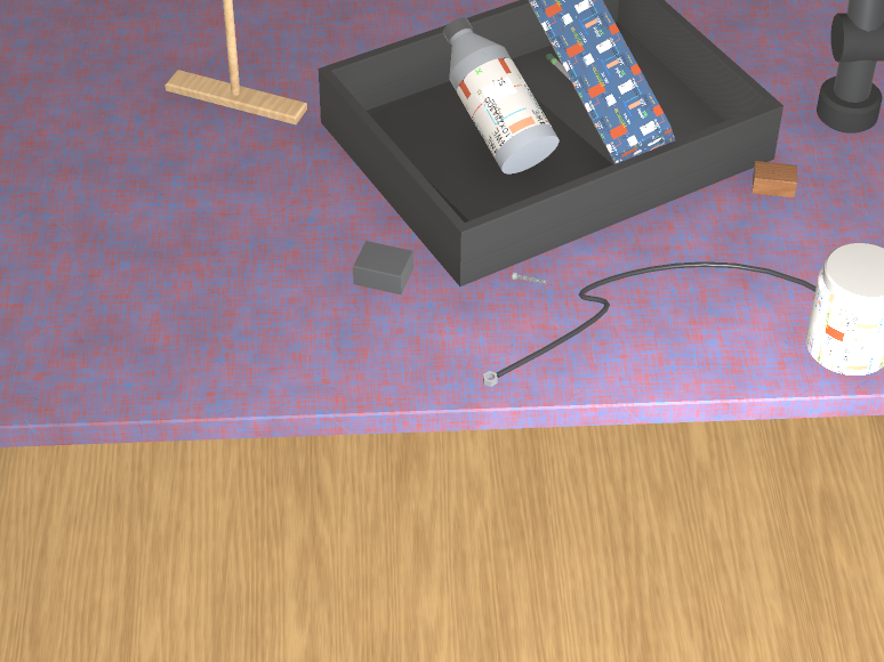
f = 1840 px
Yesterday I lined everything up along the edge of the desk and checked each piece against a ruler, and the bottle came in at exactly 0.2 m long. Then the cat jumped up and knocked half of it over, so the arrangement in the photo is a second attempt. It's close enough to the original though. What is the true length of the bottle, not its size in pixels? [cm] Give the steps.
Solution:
True size = 20.0 cm (from the question)
So the length is 20.0 cm.
